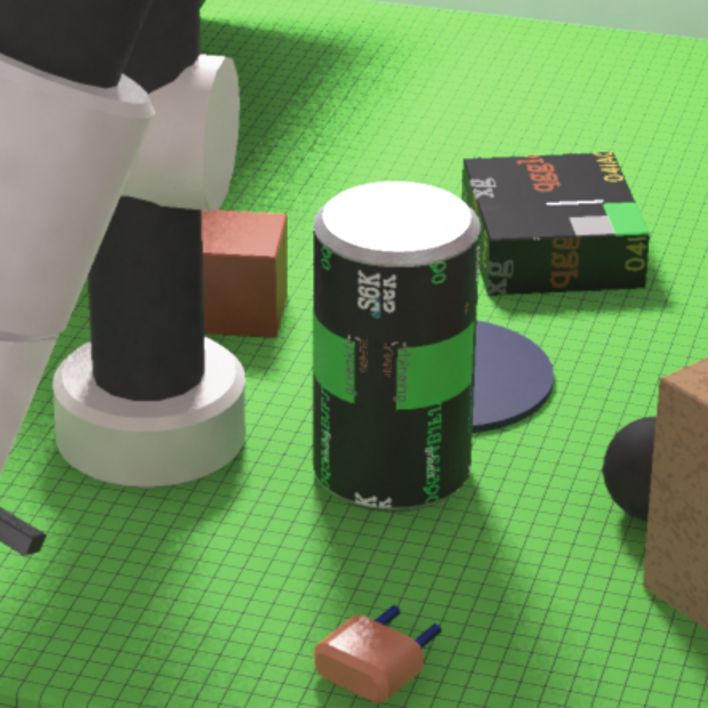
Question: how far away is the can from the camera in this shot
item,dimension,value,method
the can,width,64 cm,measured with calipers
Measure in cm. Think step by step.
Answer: 64 cm can't be right, so I'll go by the picture.
Physical size ≈ 6.4 cm
Endpoints: (314, 347), (475, 347)
Size in pixels = 475 - 314 = 161 px
Focal length ≈ 2610 px
Distance = focal length · physical size / size in pixels = 2610 · 6.4 / 161 = 103.8 cm
